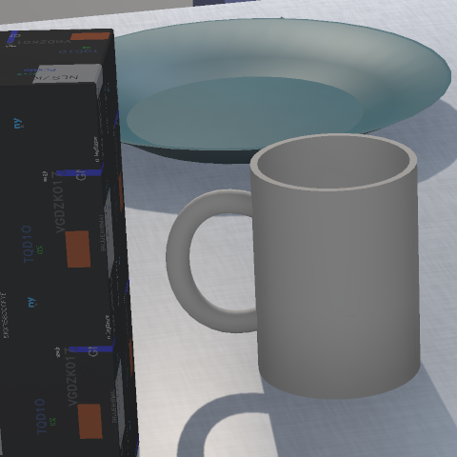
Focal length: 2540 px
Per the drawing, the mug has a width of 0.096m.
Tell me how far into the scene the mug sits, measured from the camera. Approx. 0.942m.
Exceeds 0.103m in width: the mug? No.
